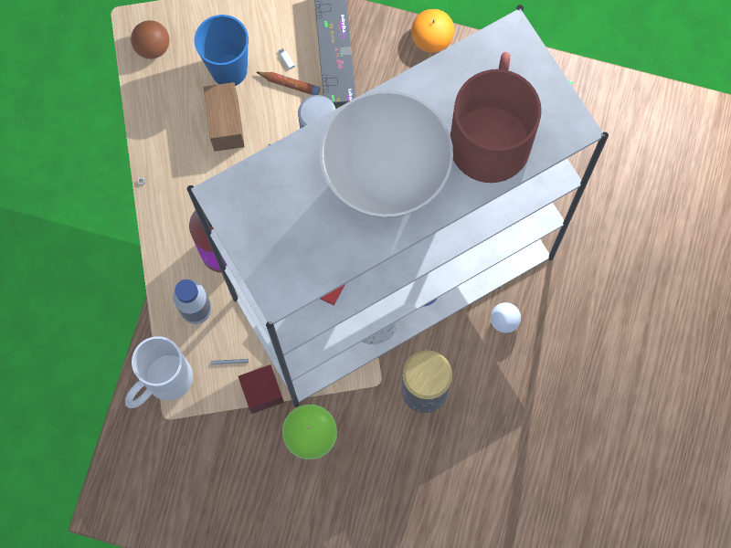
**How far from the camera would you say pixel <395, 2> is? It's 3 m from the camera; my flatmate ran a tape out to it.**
3 m, as you mentioned.

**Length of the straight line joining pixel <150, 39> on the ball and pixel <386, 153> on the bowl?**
0.7 m

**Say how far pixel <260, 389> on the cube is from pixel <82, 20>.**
I get 1.3 m.

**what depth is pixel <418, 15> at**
The camera is 2.1 m from pixel <418, 15>.

